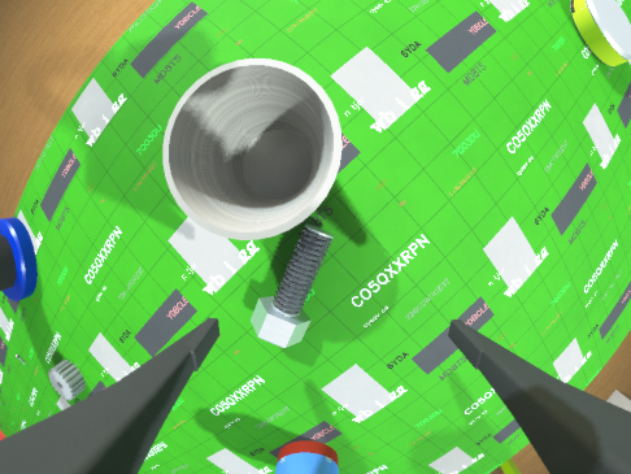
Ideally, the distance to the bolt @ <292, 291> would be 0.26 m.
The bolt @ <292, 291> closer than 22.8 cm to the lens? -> Yes
